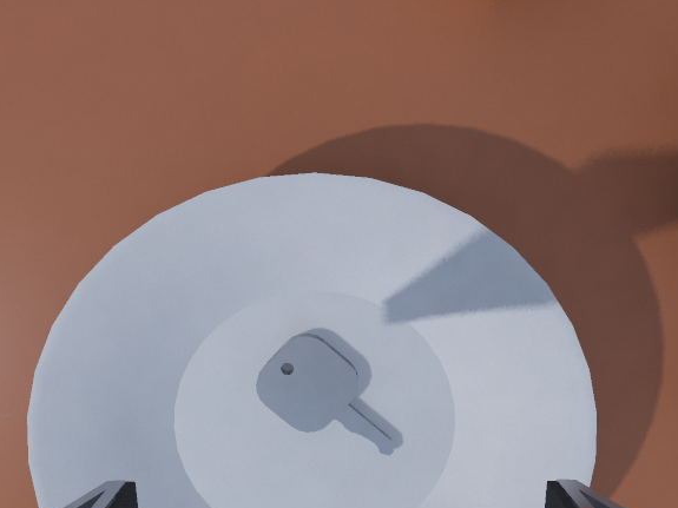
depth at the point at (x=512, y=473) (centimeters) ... 14.5
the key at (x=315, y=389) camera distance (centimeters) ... 14.4
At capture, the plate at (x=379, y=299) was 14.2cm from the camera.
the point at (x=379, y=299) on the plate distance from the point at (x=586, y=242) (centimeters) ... 6.7
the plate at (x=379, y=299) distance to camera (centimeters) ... 14.2
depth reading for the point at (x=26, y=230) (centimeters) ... 13.9
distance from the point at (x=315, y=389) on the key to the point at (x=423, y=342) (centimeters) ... 3.7
